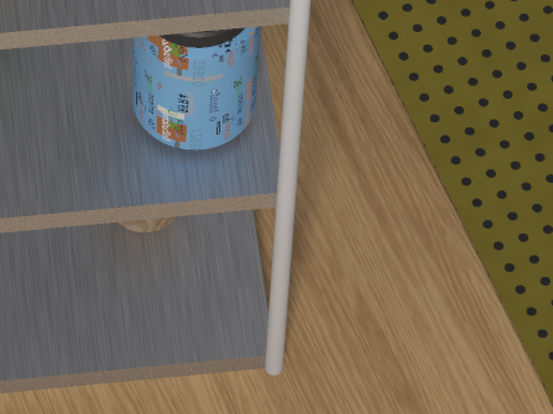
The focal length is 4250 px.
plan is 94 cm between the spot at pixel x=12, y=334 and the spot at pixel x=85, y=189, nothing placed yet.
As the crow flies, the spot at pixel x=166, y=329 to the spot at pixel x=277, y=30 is 25 cm.
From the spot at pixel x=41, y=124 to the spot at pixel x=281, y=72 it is 32 cm.
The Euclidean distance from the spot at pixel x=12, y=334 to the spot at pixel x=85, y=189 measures 20 cm.
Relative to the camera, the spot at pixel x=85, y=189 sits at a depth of 254 cm.
